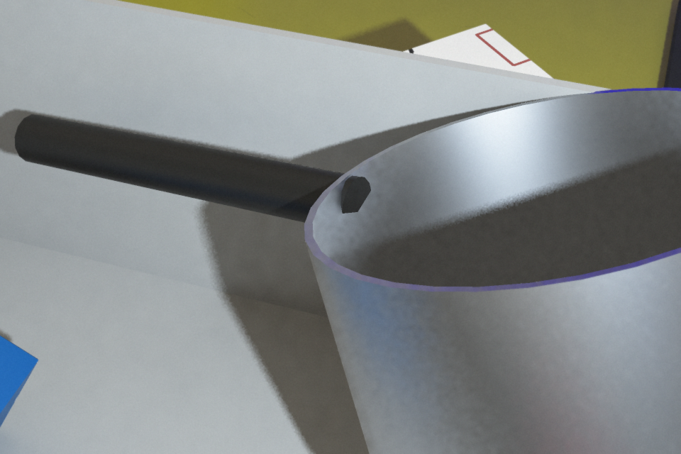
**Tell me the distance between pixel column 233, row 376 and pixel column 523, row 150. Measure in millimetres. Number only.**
193

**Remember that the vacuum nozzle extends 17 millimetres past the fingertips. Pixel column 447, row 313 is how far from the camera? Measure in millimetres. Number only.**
342

